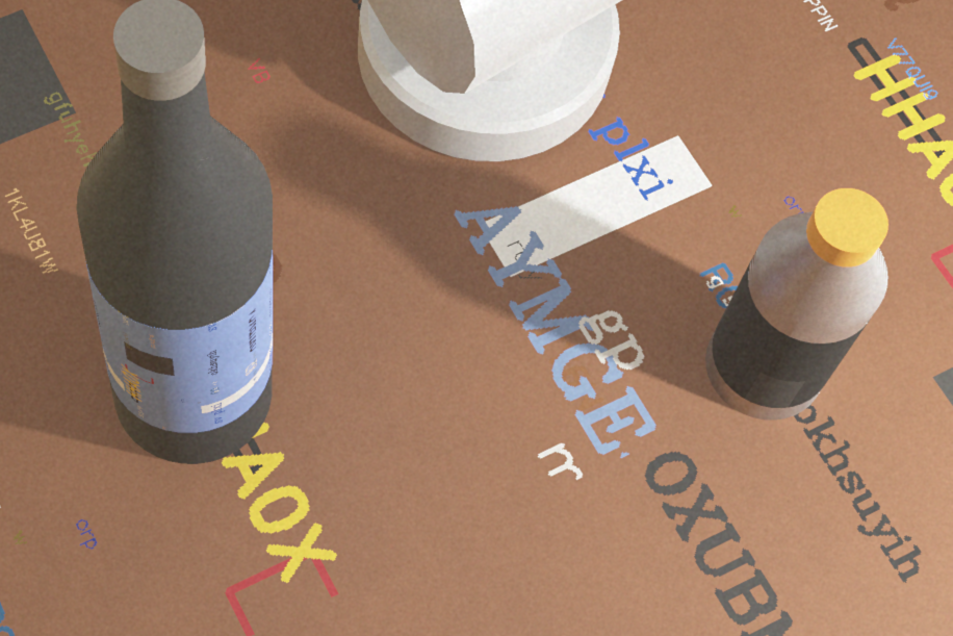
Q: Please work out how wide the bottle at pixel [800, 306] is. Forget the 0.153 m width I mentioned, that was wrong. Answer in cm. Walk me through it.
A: Depth ≈ 80.0 cm
Endpoints: (748, 266), (857, 338)
Span in the image = √((857 − 748)² + (338 − 266)²) = 131 px
Focal length ≈ 1850 px
Actual span = depth × span in the image ÷ focal length = 80.0 × 131 ÷ 1850 = 5.7 cm
